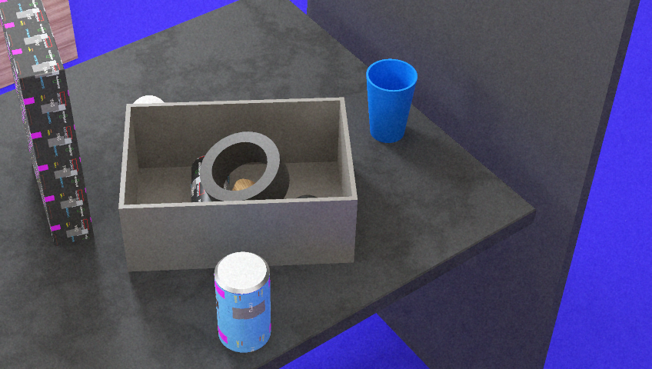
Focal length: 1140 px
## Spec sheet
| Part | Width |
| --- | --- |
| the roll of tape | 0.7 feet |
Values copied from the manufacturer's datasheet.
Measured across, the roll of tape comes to 0.7 feet.
